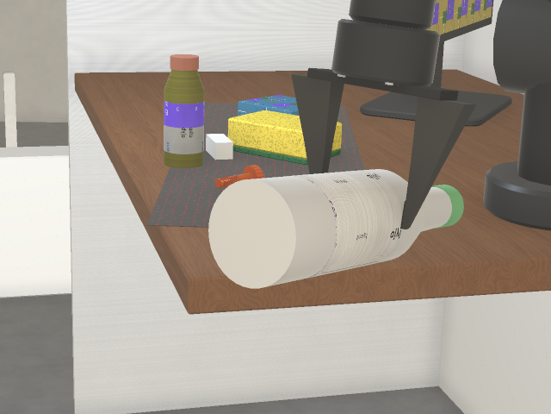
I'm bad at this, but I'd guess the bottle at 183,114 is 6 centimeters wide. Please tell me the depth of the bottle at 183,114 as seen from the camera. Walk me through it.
Actual size ≈ 4.1 cm
Edges: (164, 111), (203, 111)
Size in pixels = 203 - 164 = 39 px
Focal length ≈ 1100 px
Depth = focal length × actual size / size in pixels = 1100 × 4.1 / 39 = 115.6 cm
